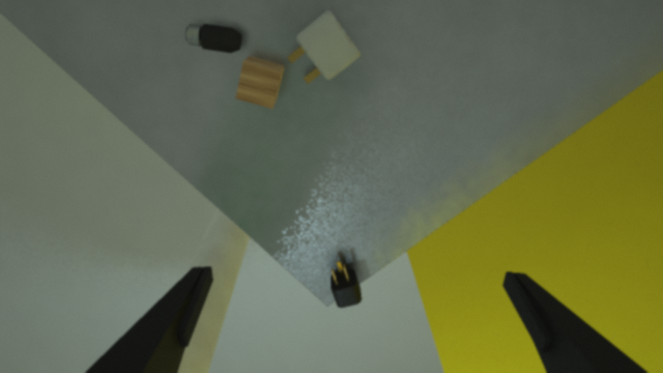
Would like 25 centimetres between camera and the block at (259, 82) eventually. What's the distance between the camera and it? 35.5 centimetres
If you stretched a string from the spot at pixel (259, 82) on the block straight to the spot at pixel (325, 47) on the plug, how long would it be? 6.2 centimetres
